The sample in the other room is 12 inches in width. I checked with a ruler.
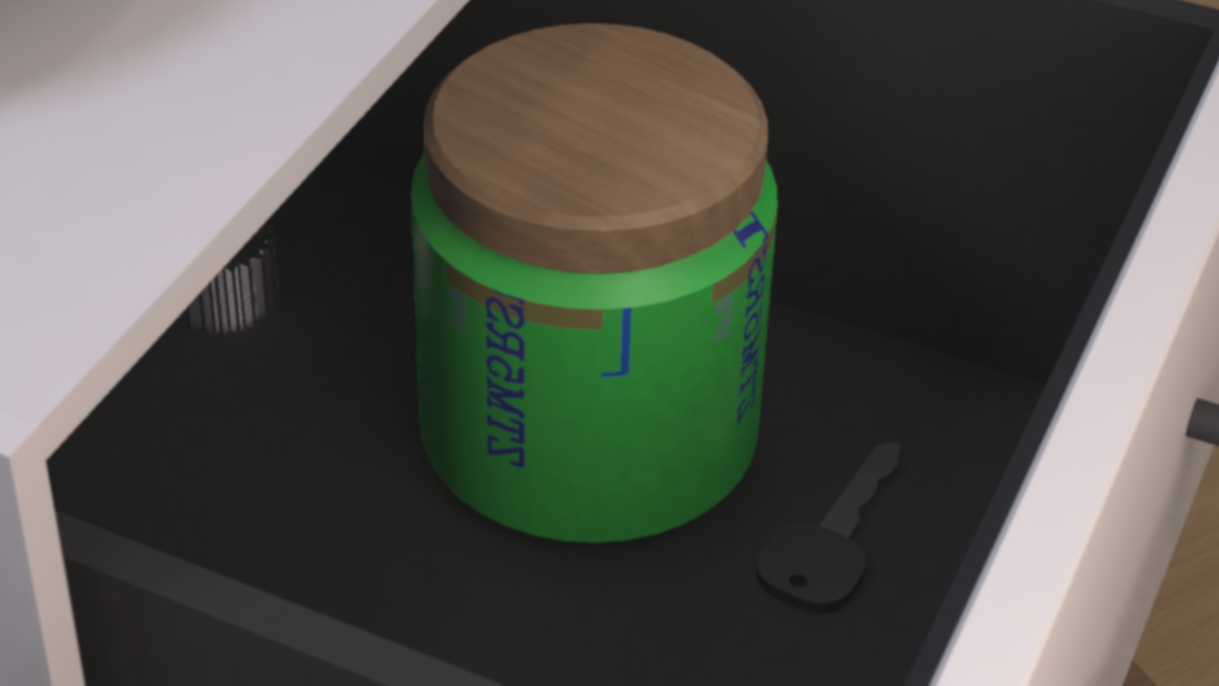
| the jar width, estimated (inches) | 3 |
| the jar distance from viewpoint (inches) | 19.1 |
